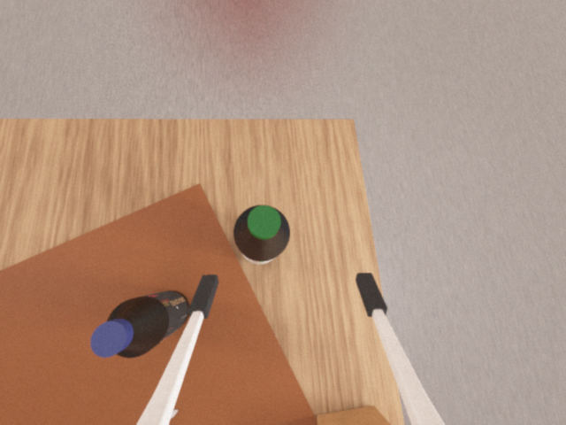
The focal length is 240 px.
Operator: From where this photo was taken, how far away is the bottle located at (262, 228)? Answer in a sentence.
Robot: I'd estimate 215 millimetres.
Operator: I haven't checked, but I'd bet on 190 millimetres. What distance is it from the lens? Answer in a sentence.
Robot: It's 215 millimetres away.
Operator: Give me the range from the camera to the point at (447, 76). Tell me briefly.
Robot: Somewhere near 1503 millimetres.
